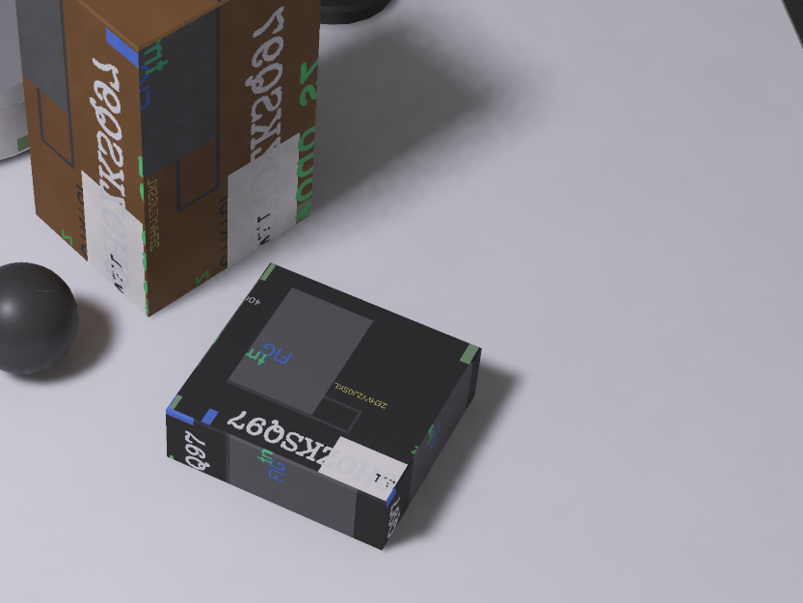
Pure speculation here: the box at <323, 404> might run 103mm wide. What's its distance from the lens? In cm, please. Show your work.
Real span ~ 8.8 cm
Endpoints: (207, 351), (439, 453)
Span in the image = sqrt((439 - 207)**2 + (453 - 351)**2) = 253 px
Focal length ~ 2160 px
Depth = focal length * real span / span in the image = 2160 * 8.8 / 253 = 75.1 cm
